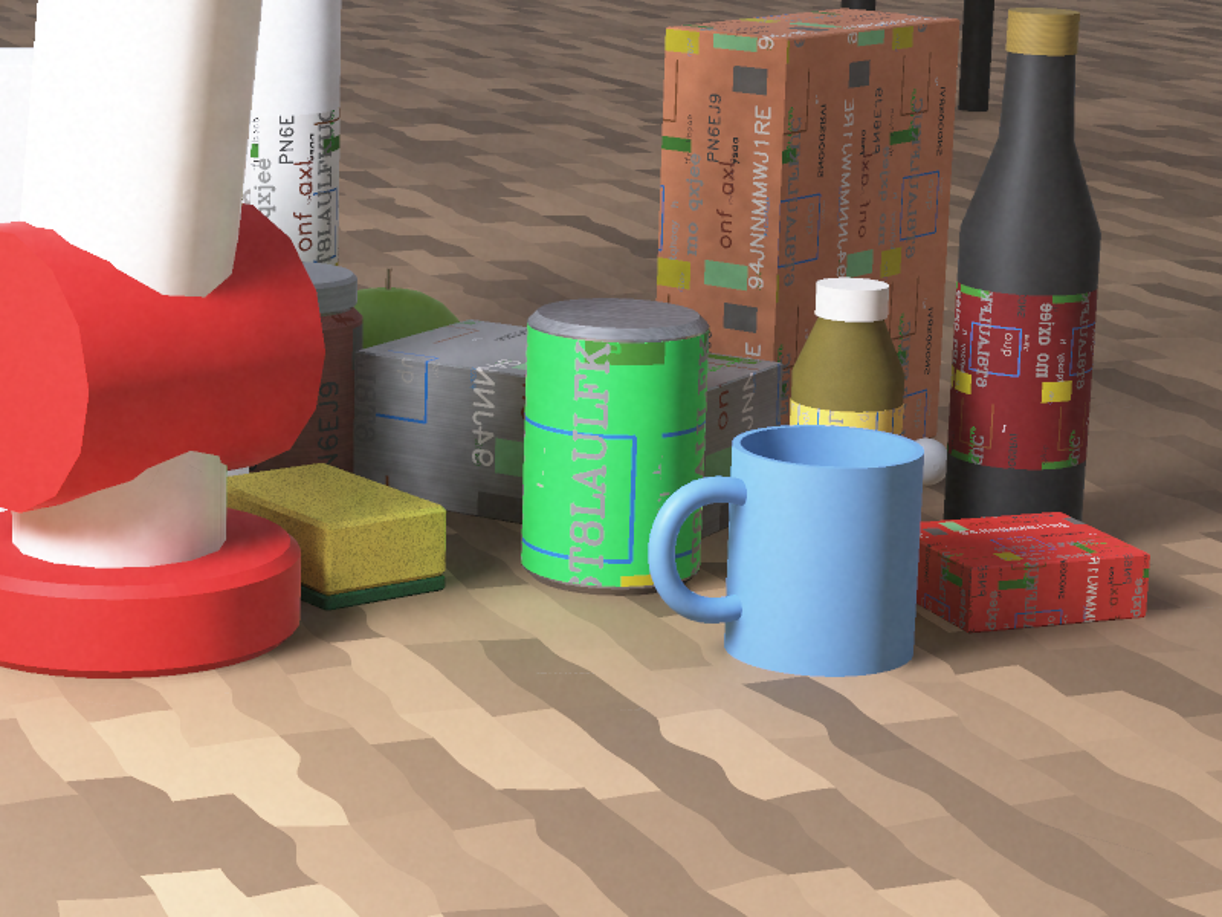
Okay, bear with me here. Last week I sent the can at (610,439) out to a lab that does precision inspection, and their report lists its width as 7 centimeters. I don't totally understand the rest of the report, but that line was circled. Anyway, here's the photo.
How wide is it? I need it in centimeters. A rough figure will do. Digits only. 7
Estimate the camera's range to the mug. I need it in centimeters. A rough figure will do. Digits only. 113
